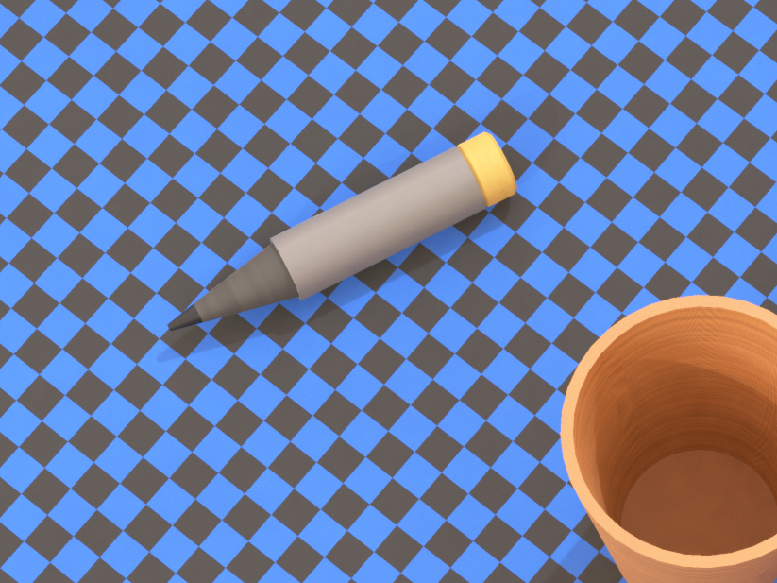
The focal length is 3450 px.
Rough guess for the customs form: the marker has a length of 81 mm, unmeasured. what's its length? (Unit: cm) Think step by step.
Distance: about 92.4 cm
Opposite edges: (169, 327), (505, 159)
Size in pixels = sqrt((505 - 169)^2 + (327 - 159)^2) = 376 px
Actual size = distance * size in pixels / focal length = 92.4 * 376 / 3450 = 10.1 cm
